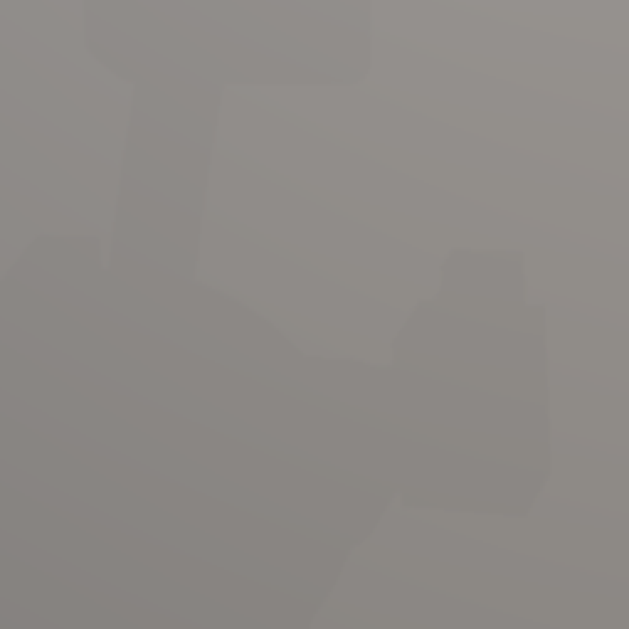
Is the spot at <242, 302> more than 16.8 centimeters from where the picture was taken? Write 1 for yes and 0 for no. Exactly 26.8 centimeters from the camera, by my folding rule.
1
